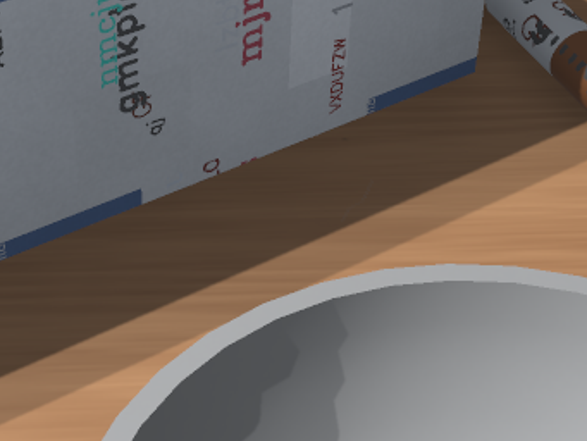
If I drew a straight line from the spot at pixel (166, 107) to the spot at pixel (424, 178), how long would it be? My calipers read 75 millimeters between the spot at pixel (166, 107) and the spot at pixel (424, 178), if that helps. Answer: 75 millimeters
